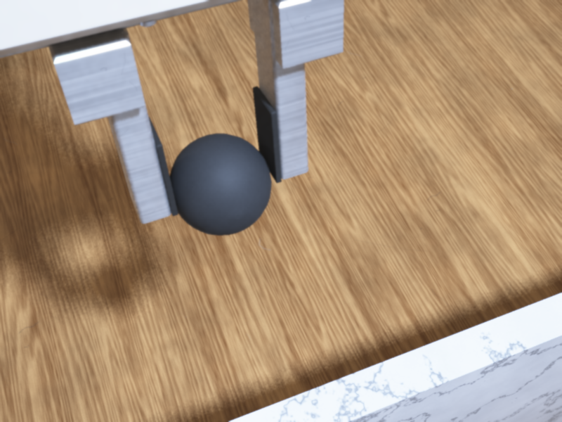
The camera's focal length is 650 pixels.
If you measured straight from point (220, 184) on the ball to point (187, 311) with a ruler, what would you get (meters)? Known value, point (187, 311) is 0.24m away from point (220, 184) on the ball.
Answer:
0.24 m
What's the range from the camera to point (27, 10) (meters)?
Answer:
0.127 m
